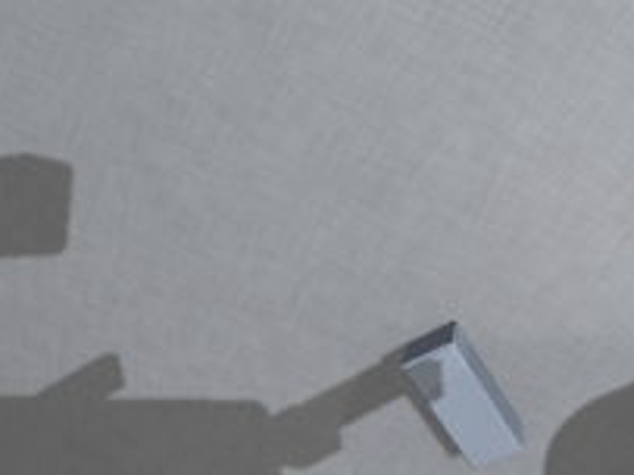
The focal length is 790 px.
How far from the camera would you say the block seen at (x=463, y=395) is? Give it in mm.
299
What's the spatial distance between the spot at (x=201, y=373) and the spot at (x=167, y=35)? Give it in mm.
146
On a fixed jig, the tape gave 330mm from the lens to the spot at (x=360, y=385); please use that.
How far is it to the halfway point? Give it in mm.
165
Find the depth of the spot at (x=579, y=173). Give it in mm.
275
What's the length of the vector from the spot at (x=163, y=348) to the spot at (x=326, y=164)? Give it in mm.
115
